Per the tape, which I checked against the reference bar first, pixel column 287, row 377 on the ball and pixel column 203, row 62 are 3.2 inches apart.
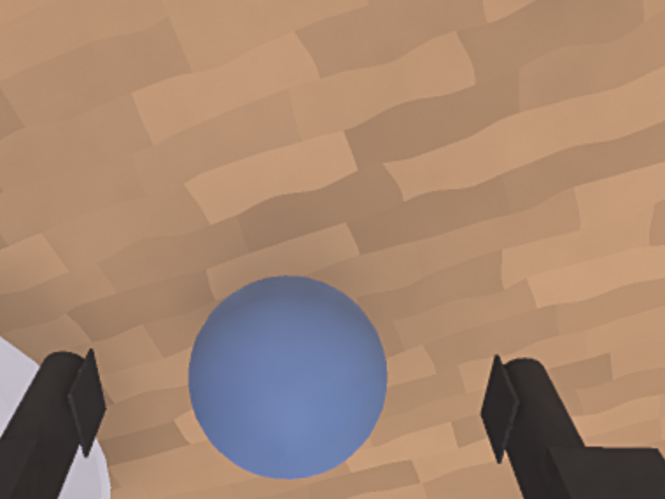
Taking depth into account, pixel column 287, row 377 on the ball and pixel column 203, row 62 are 3.2 inches apart.
